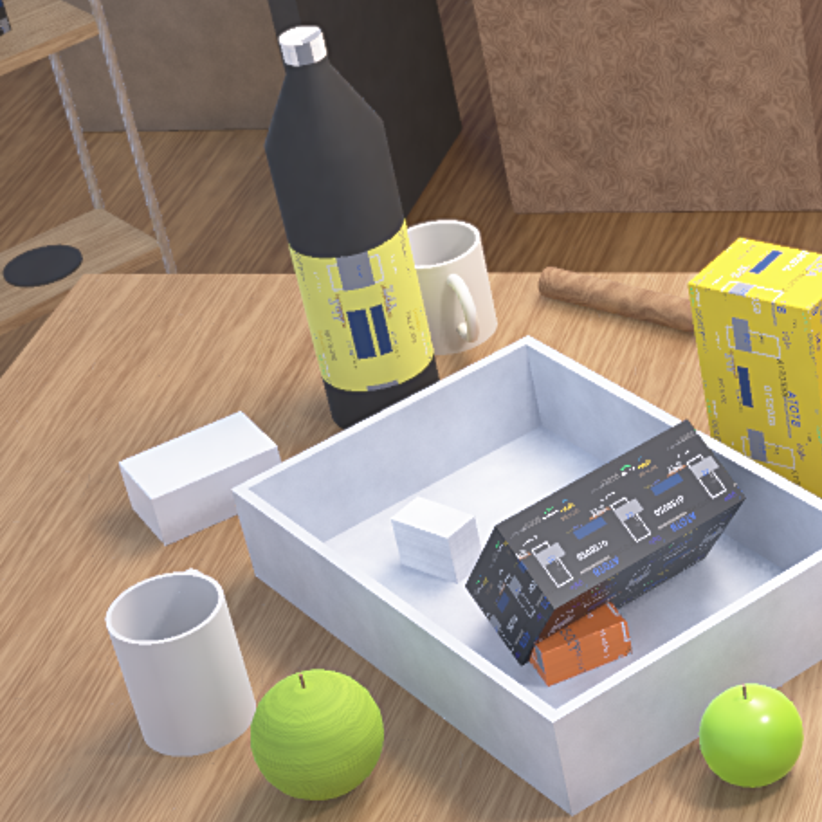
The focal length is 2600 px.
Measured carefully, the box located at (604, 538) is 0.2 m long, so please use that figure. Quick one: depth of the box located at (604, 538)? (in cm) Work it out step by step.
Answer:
Actual span: about 20.0 cm (as stated)
Edges: (483, 610), (723, 468)
Span in pixels = sqrt((723 - 483)^2 + (610 - 468)^2) = 279 px
Depth = focal length * actual span / span in pixels = 2600 * 20.0 / 279 = 186.4 cm
